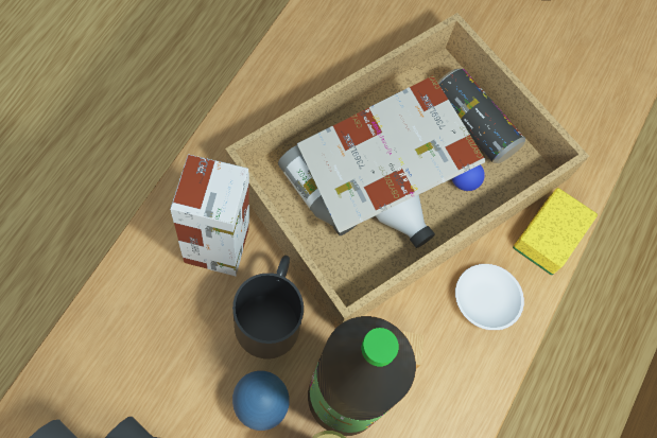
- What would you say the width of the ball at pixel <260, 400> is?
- Approx. 0.064 metres.
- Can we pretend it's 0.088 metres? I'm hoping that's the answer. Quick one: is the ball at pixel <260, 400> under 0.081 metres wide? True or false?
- True.
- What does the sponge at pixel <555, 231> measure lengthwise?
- Approx. 0.099 metres.
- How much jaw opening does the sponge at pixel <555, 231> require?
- Approx. 0.06 metres.
